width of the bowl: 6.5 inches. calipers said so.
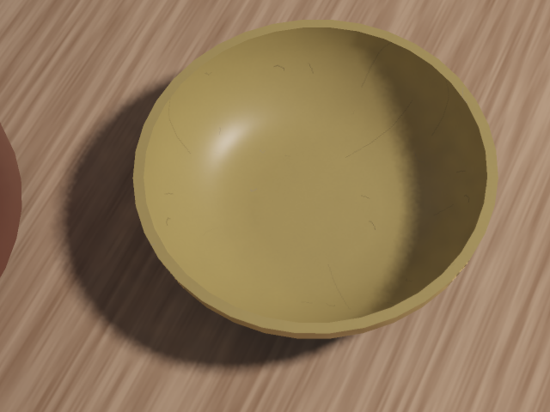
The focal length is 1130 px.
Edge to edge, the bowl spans 6.5 inches.
